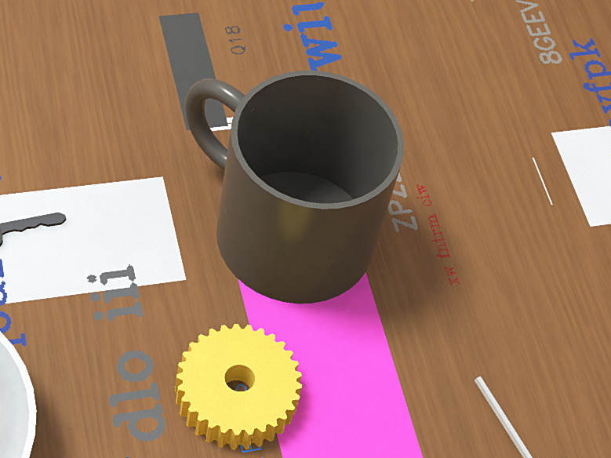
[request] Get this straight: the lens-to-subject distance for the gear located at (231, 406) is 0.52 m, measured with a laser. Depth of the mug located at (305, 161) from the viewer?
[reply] 0.59 m.
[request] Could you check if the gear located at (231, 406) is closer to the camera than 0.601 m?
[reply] Yes.
